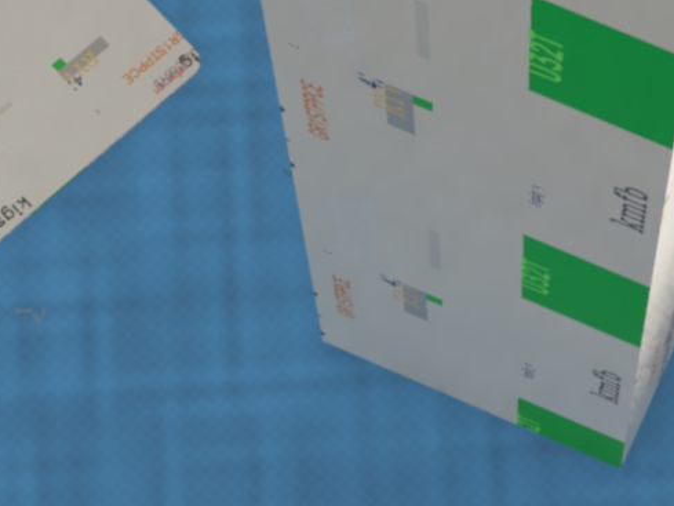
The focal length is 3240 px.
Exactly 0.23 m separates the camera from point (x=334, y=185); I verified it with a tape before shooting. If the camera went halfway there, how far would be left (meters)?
0.115

